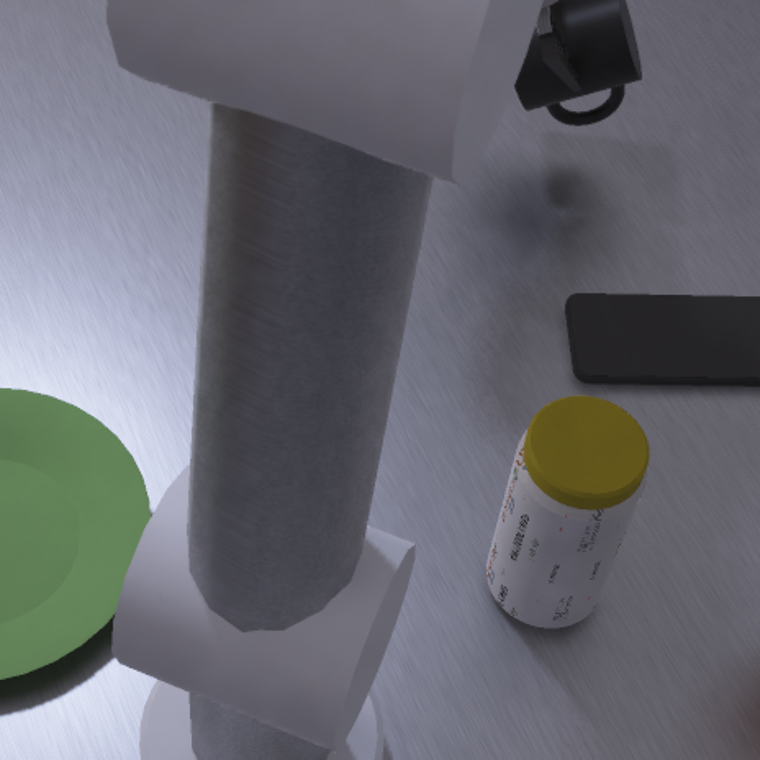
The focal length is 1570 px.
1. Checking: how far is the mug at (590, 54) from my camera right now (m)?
1.051 metres
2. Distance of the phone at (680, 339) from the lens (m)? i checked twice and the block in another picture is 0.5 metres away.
1.052 metres
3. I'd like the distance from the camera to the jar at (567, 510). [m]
0.825 metres
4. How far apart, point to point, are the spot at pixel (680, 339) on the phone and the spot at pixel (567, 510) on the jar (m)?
0.27 metres
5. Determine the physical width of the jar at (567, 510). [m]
0.068 metres
